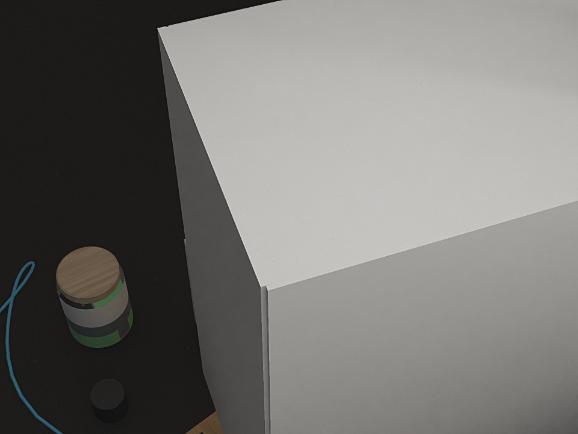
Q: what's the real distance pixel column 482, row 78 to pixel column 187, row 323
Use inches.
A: 23.1
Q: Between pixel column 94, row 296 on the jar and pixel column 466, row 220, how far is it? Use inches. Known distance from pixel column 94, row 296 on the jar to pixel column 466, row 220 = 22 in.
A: 22
